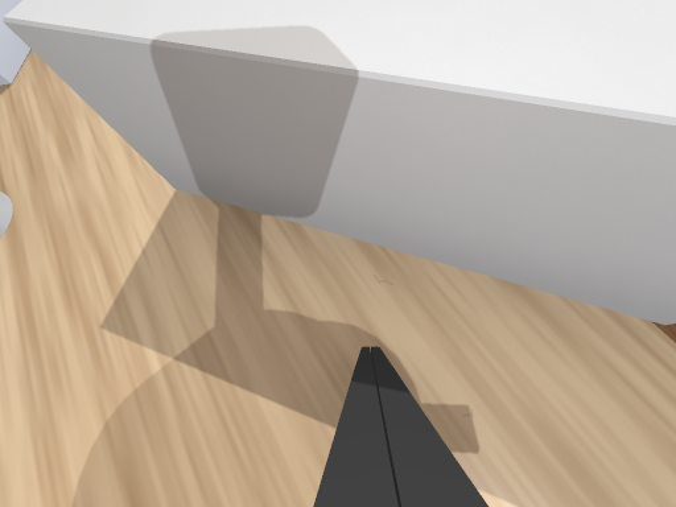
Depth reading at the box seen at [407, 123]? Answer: 2.6 in
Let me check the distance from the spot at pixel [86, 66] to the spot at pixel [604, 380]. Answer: 7.5 in
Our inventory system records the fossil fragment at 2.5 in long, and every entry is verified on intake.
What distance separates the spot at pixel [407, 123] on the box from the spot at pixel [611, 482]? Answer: 4.9 in
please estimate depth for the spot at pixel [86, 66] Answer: 3.4 in
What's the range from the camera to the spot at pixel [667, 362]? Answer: 4 in
